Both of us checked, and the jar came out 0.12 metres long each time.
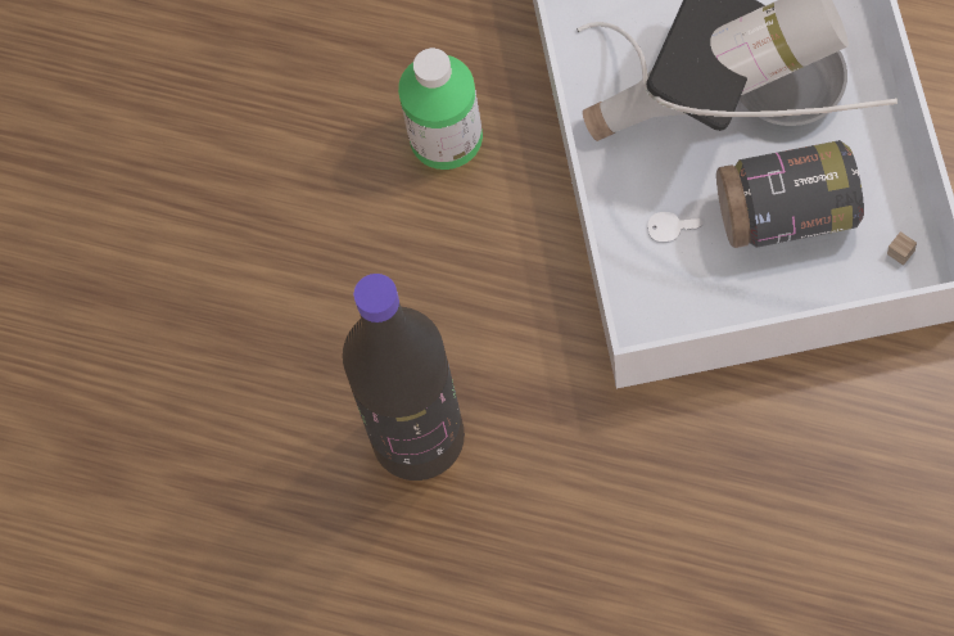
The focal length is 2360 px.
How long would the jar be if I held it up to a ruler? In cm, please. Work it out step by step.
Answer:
Physical size = 12.0 cm (your figure)
Answer: 12.0 cm
